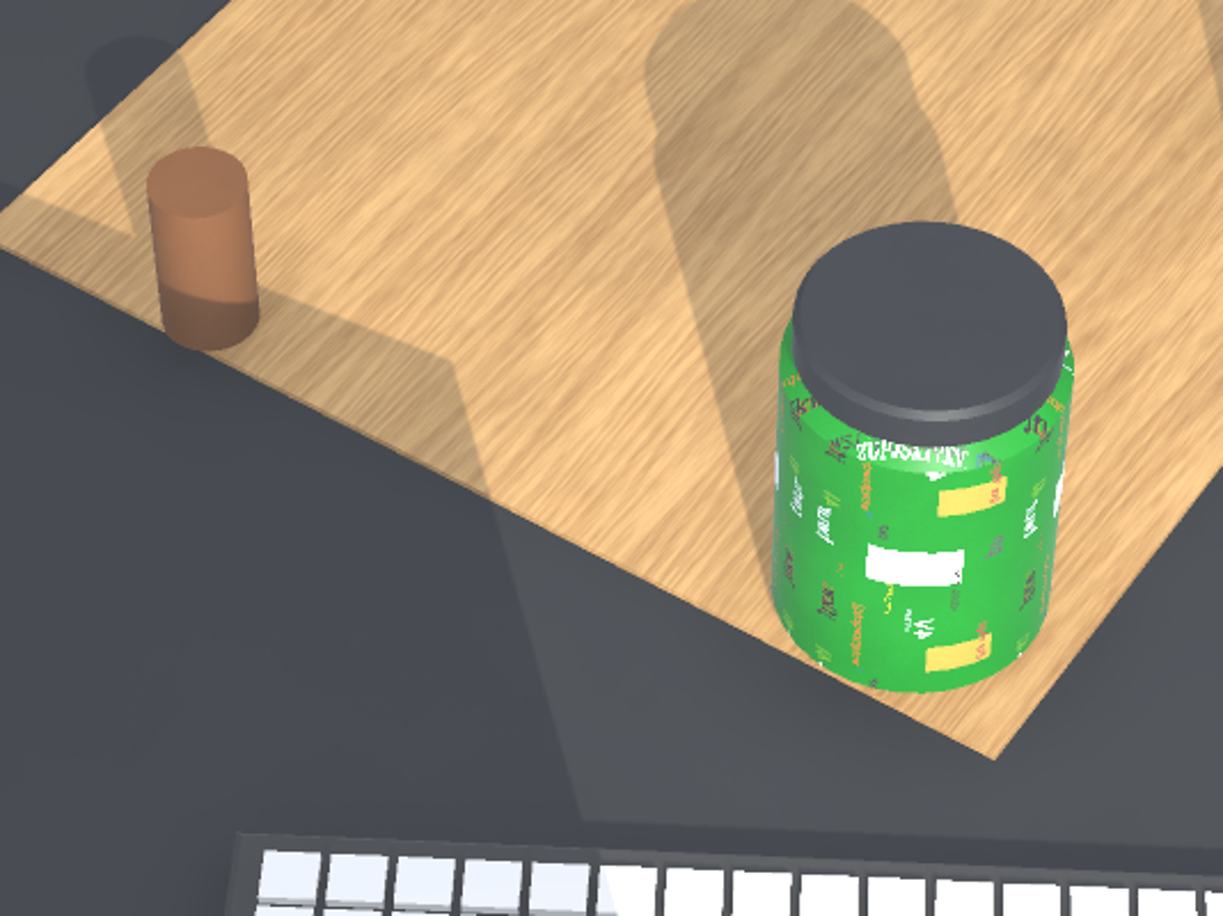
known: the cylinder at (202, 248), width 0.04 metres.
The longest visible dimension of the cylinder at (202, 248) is 0.09 metres.
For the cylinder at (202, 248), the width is 0.04 metres.
